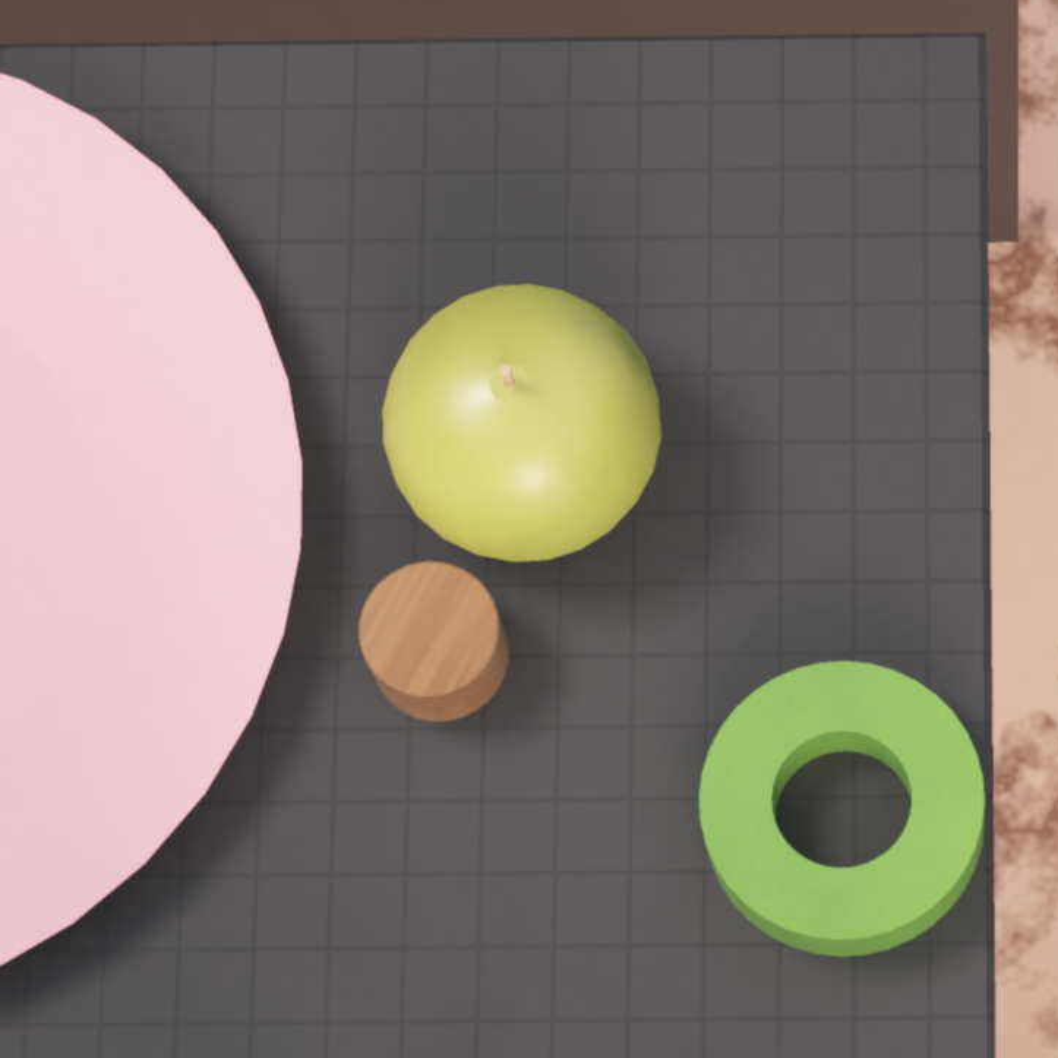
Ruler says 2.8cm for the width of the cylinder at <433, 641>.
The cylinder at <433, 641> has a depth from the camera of 100.2cm.
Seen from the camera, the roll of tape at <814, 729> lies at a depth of 100cm.
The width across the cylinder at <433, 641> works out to 2.8cm.
